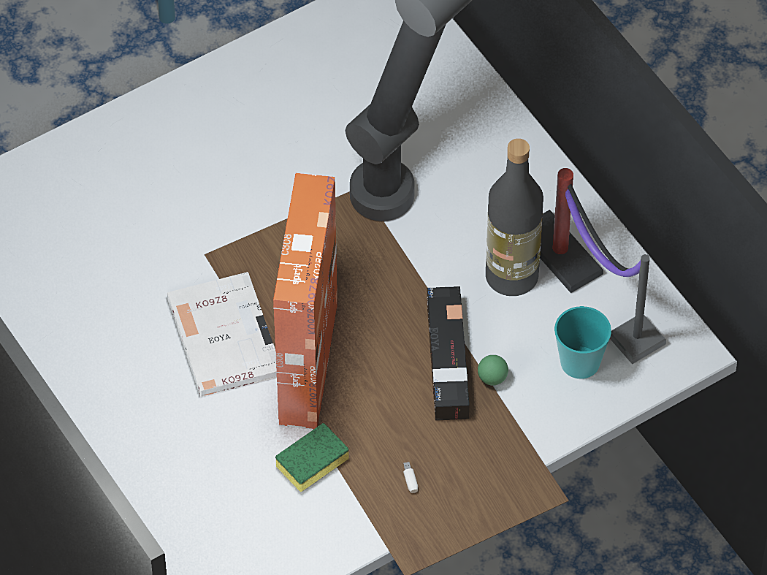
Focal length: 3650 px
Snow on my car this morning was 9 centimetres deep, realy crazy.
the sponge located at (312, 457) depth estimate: 499 centimetres
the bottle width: 7 centimetres
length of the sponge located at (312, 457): 9 centimetres
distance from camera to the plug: 498 centimetres
